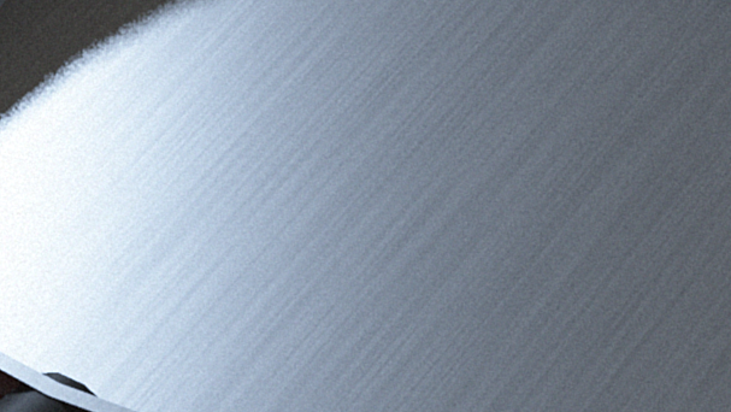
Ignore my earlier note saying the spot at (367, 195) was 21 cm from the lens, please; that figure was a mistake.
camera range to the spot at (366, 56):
69.2 cm
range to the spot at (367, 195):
66.4 cm
